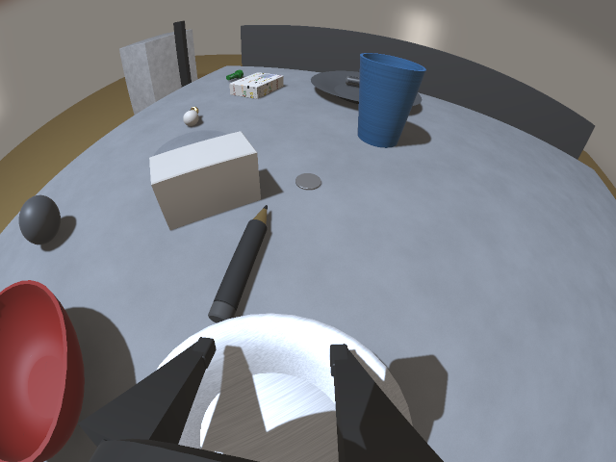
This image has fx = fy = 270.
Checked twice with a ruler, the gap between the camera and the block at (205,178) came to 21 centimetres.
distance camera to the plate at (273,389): 14.2 centimetres
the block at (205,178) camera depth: 21 centimetres
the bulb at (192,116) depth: 35.3 centimetres
